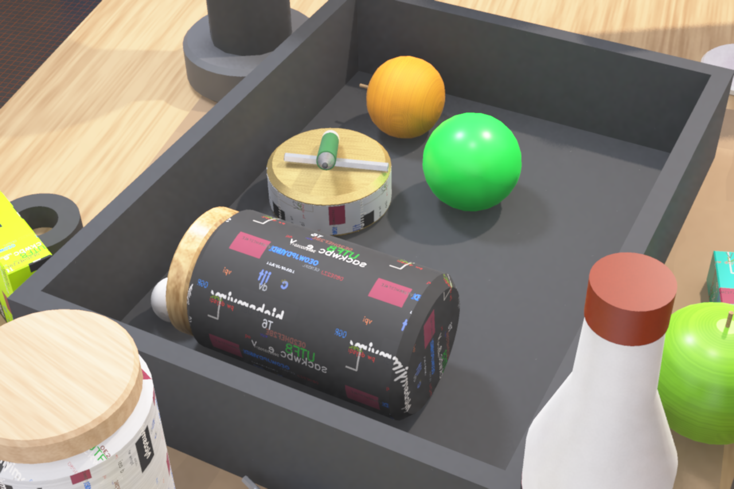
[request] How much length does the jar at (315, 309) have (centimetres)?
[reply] 16.7 cm
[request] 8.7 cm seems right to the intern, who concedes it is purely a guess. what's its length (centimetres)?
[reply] 16.7 cm
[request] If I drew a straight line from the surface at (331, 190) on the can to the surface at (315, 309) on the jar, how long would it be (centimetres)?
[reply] 15.8 cm
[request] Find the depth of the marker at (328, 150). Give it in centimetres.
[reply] 68.1 cm
